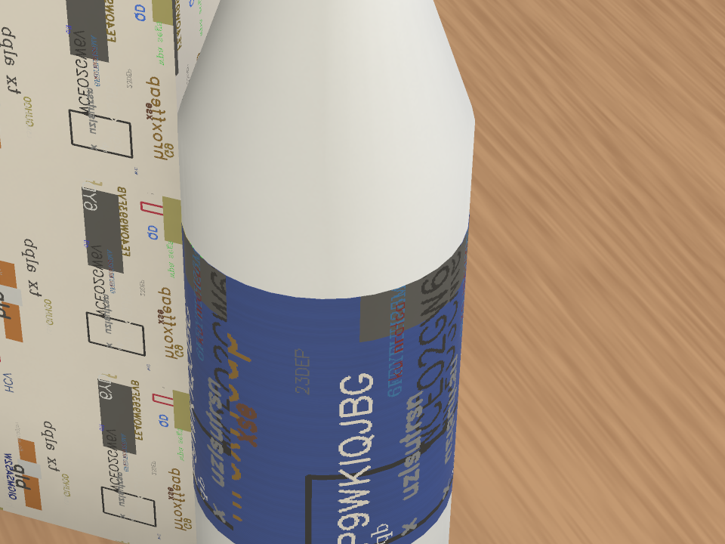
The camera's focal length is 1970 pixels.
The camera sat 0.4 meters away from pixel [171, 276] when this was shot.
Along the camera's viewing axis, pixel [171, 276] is 0.4 meters out.
